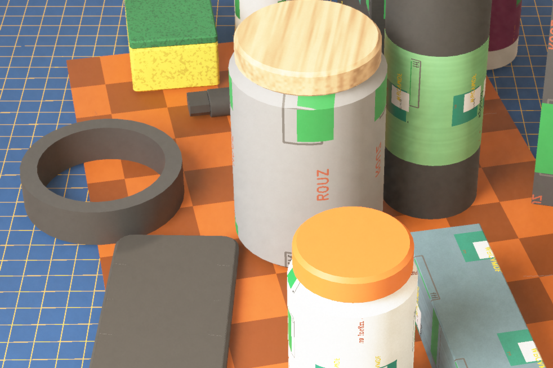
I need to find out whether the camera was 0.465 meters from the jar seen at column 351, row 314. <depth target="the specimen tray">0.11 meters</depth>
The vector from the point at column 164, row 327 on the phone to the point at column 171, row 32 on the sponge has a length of 0.257 meters.
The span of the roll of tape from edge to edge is 0.094 meters.
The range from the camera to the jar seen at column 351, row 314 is 0.675 meters.
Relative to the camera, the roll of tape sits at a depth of 0.861 meters.
